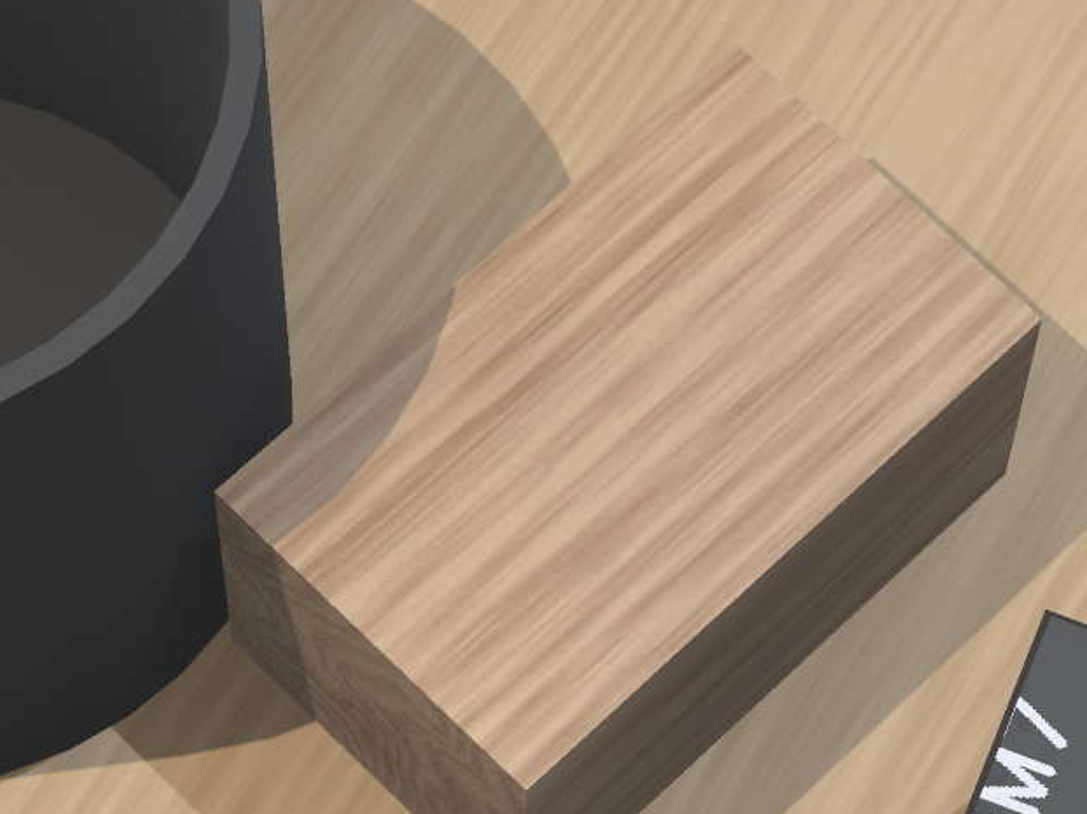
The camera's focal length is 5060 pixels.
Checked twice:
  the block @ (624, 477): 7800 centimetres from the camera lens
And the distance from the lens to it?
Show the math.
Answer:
7800 centimetres can't be right, so I'll go by the picture.
Real size: about 8.4 cm
Edge pixels: (334, 738), (912, 203)
Size in the image = sqrt((912 - 334)^2 + (738 - 203)^2) = 788 px
Distance from the camera = focal length * real size / size in the image = 5060 * 8.4 / 788 = 53.9 cm
